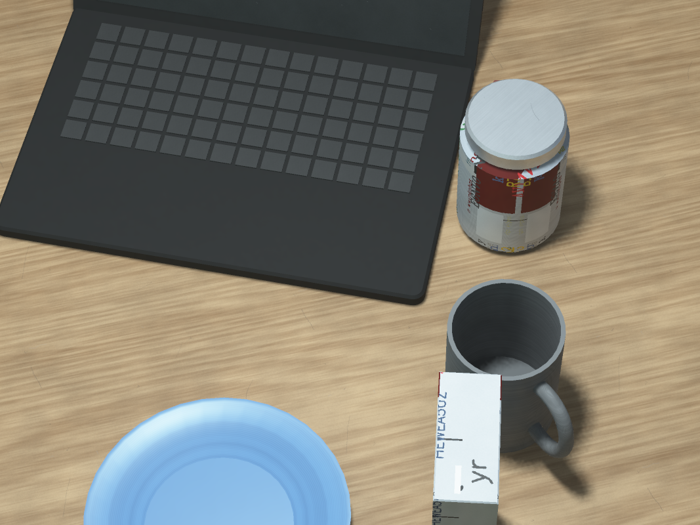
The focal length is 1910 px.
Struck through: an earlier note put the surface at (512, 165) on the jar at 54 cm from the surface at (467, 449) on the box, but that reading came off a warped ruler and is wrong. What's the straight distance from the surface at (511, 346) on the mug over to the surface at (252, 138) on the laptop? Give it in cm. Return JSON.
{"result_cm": 25.9}
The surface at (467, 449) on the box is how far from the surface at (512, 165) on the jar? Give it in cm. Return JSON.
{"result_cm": 26.1}
